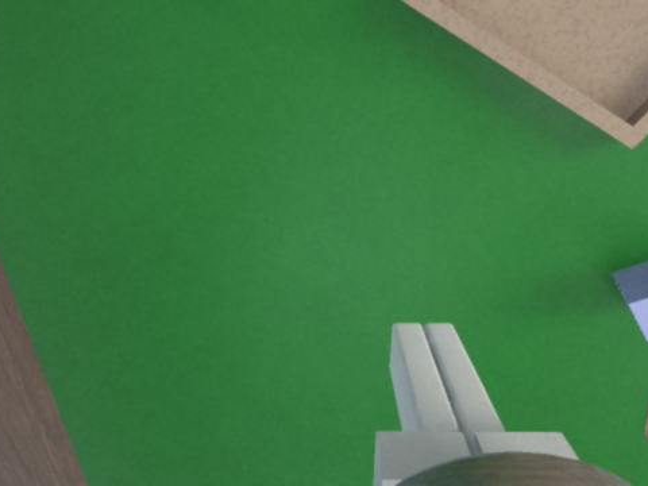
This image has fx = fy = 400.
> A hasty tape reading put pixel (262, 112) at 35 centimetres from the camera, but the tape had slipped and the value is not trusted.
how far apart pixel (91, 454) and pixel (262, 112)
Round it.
Around 59 centimetres.
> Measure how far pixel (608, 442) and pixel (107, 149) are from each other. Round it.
Around 44 centimetres.
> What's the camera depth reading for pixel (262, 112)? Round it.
Around 26 centimetres.
